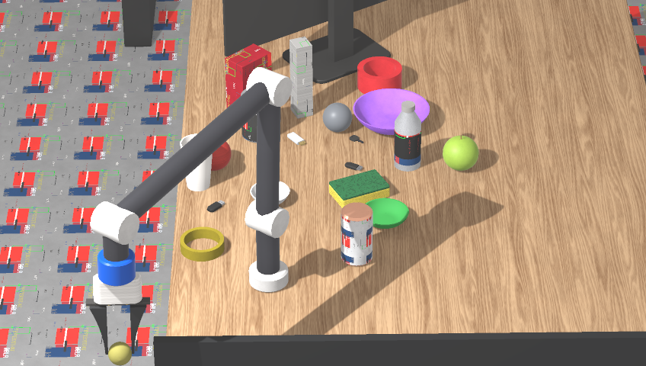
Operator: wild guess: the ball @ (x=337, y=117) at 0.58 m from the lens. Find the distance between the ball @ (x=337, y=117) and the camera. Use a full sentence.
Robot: The ball @ (x=337, y=117) has a depth from the camera of 5.3 m.
